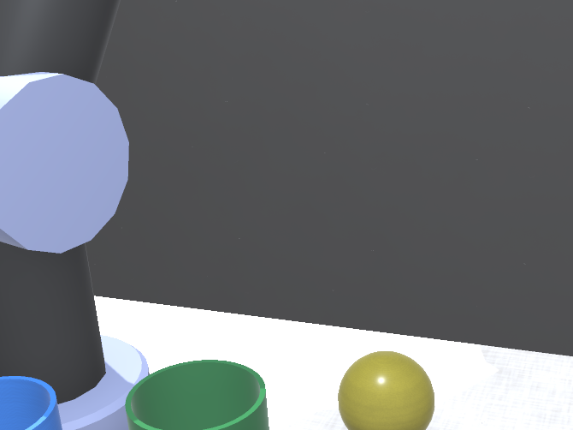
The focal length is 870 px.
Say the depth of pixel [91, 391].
56.3 cm
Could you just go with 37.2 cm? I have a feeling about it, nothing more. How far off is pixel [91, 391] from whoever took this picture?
56.3 cm
